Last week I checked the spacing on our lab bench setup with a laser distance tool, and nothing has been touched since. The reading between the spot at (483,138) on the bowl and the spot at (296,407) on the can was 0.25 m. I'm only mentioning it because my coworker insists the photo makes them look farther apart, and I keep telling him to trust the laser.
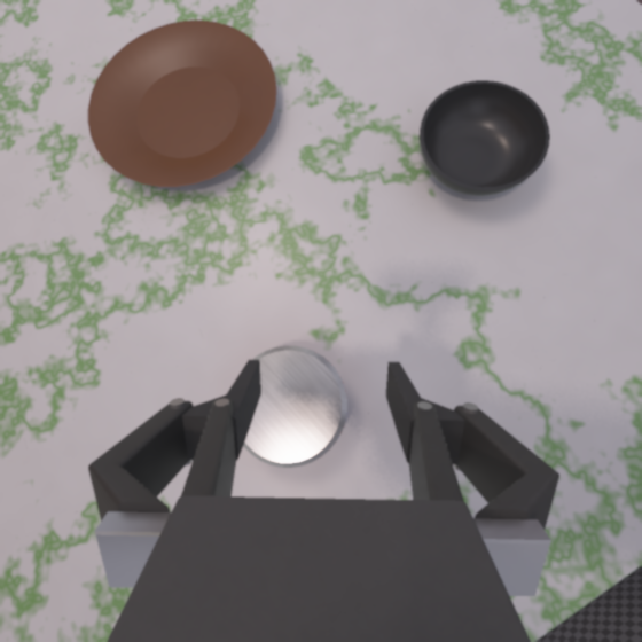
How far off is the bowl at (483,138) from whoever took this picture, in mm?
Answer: 276 millimeters
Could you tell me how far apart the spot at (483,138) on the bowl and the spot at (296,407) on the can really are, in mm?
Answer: 250 millimeters
